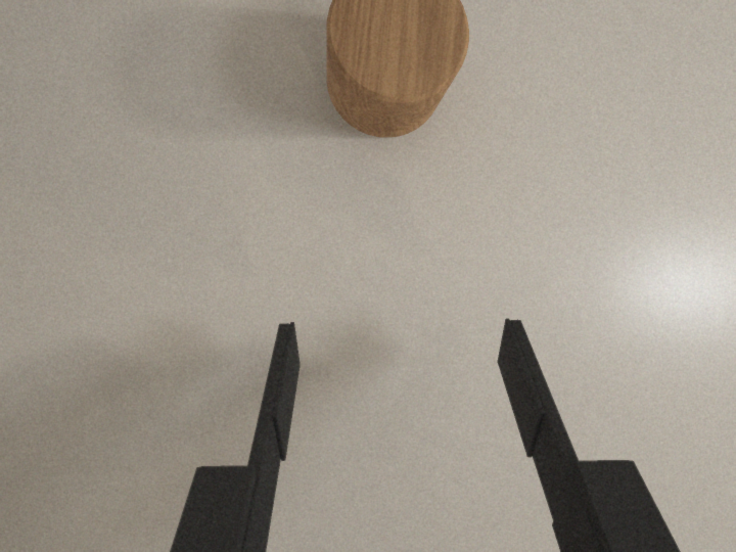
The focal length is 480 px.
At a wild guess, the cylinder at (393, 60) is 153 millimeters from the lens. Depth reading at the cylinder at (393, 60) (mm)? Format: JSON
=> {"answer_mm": 171}
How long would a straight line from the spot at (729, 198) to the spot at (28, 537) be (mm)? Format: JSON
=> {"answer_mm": 344}
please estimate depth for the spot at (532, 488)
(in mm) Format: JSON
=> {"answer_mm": 216}
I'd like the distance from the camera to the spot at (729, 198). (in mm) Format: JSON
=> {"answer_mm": 227}
